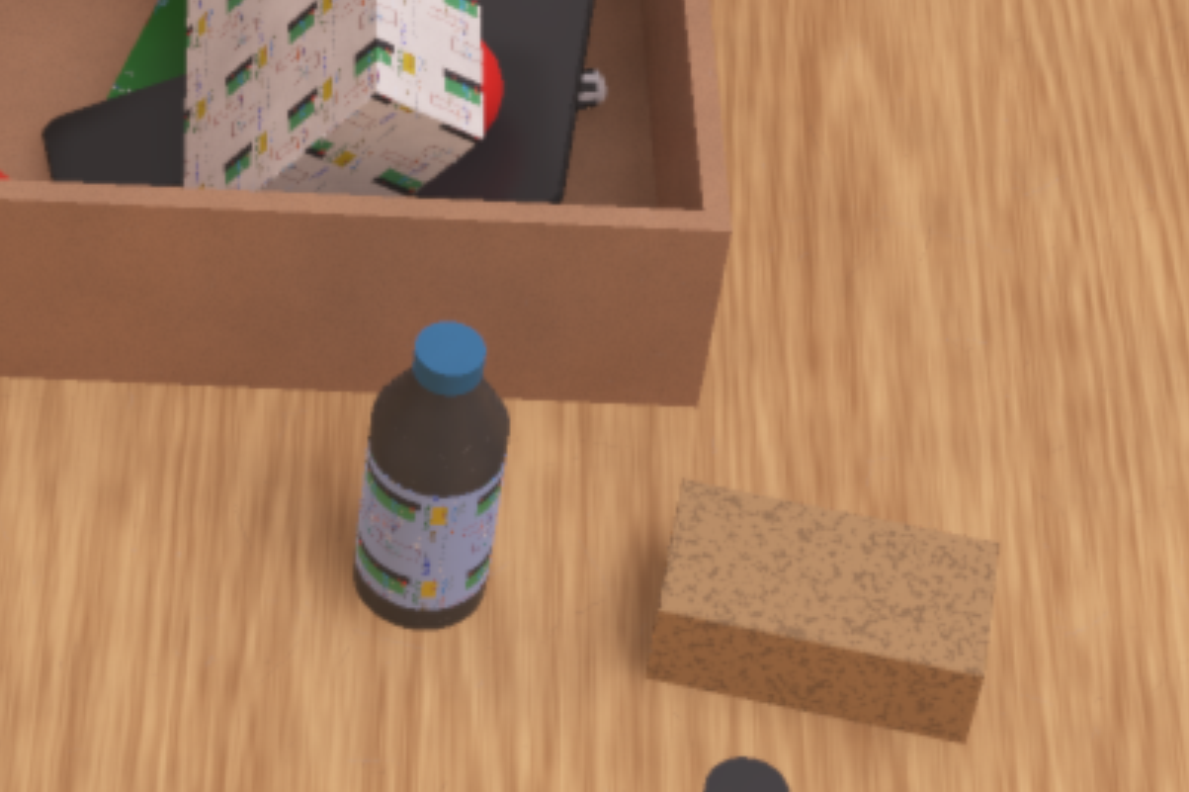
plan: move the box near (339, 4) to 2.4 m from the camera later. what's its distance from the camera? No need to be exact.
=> 2 m
